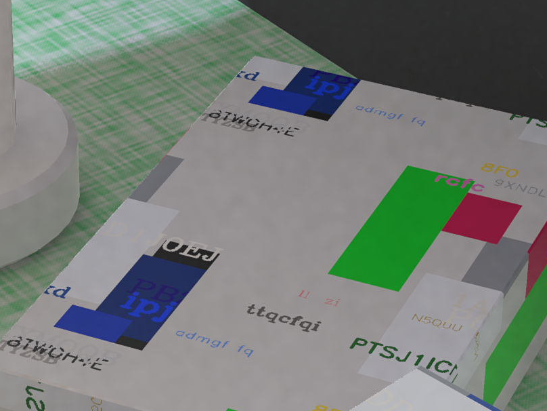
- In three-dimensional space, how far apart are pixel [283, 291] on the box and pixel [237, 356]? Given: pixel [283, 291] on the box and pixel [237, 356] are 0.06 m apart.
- 0.06 m.
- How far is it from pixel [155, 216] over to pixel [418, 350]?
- 0.18 m.
